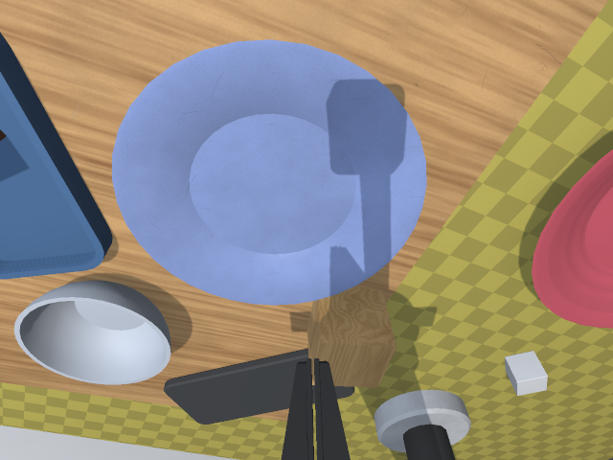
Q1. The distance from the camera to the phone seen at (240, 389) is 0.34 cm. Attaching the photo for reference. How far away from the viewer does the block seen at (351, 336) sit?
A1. 0.241 m.

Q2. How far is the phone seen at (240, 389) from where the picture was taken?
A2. About 0.337 m, going by the photo. Is 0.34 cm a typo?

